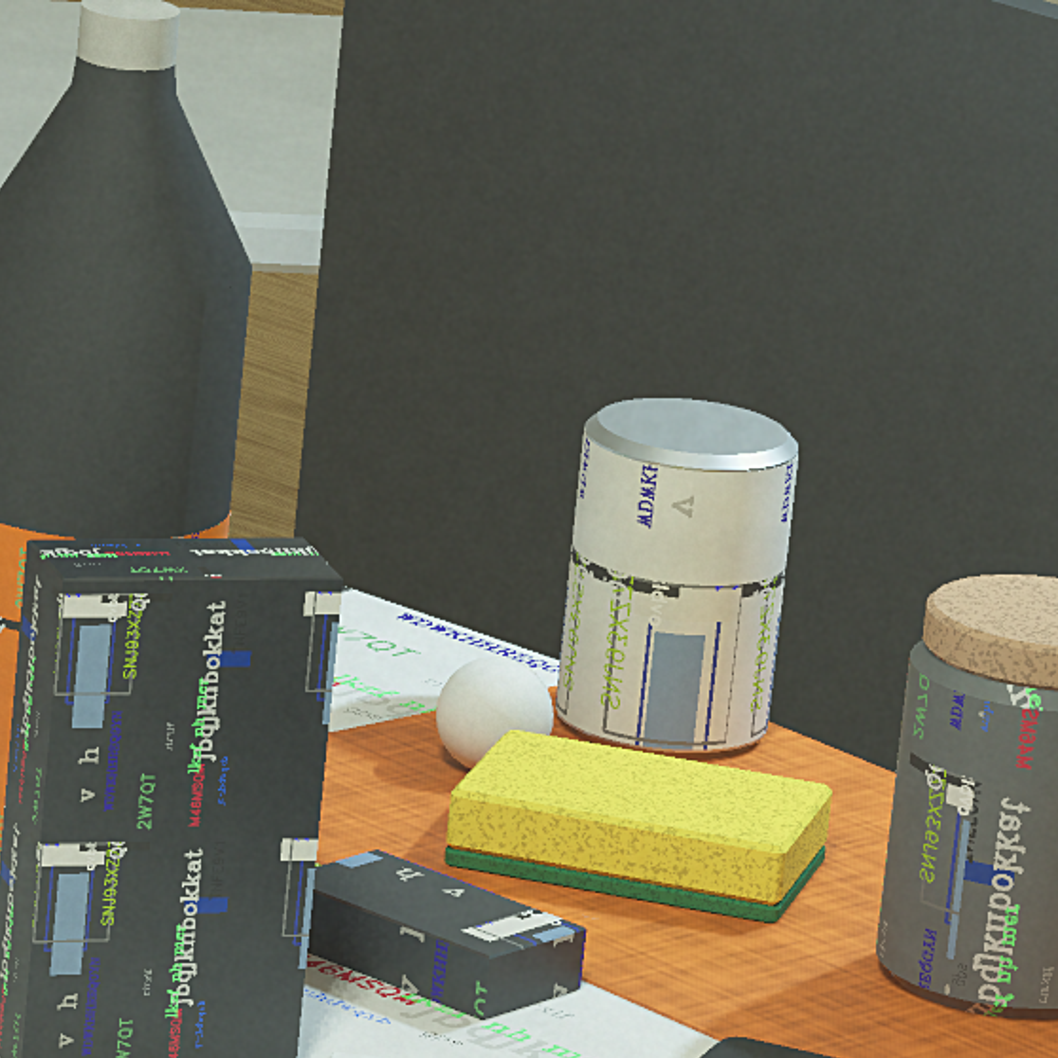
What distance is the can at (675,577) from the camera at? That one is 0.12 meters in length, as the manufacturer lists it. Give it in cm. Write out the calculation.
Physical size: about 12.0 cm (your figure)
Opposite edges: (656, 754), (695, 400)
Apparent size = sqrt((695 - 656)^2 + (754 - 400)^2) = 356 px
Focal length: about 8790 px
Distance from the camera = focal length * physical size / apparent size = 8790 * 12.0 / 356 = 296.3 cm
